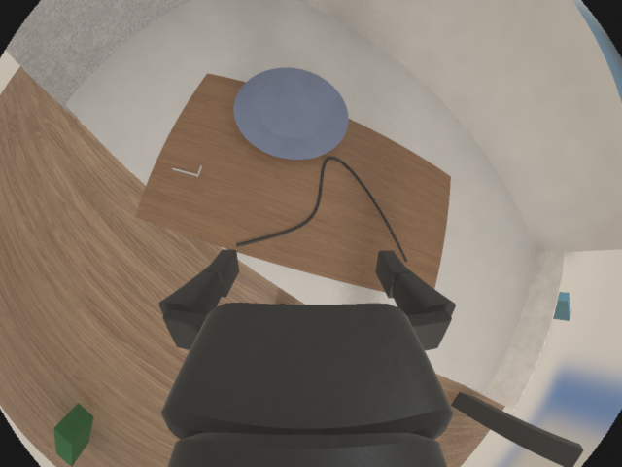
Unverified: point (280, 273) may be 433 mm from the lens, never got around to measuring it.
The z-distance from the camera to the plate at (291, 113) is 378 mm.
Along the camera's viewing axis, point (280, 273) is 362 mm out.
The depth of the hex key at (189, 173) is 325 mm.
